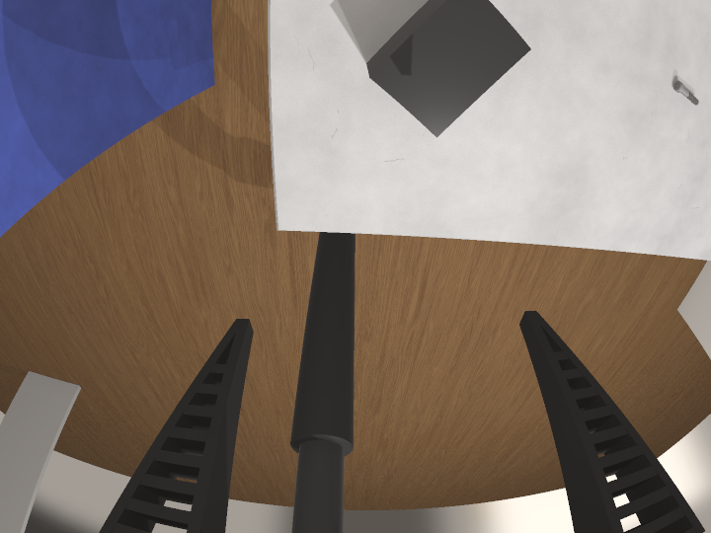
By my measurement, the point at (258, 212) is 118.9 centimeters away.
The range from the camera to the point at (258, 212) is 118.9 centimeters.
